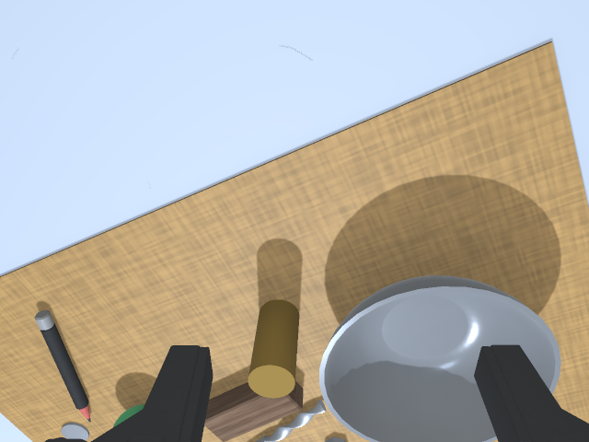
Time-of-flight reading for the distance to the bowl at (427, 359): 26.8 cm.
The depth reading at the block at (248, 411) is 27.7 cm.
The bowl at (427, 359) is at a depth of 26.8 cm.
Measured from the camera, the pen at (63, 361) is 27.8 cm away.
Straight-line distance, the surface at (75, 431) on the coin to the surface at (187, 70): 24.5 cm.
